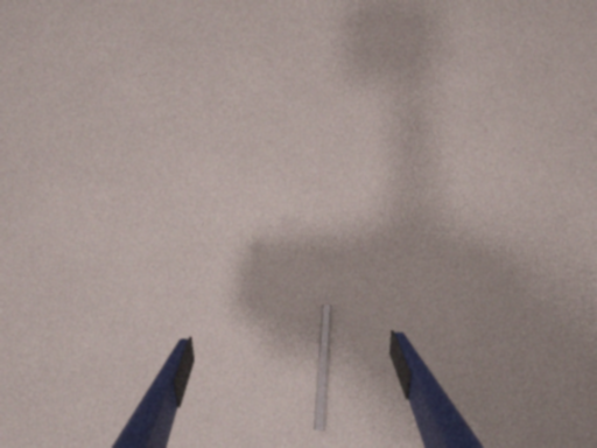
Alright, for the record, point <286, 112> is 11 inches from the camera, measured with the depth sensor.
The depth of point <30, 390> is 8.5 inches.
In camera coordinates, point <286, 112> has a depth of 11 inches.
